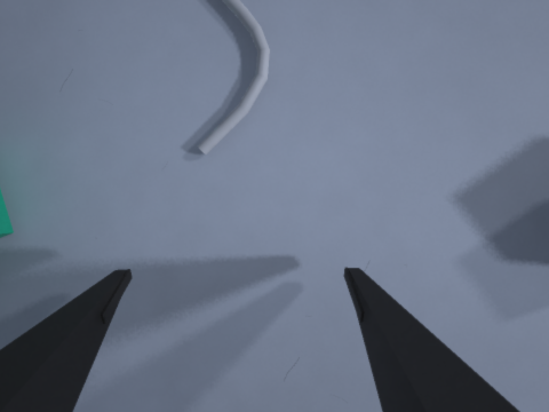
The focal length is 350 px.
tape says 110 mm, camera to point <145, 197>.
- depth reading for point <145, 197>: 110 mm
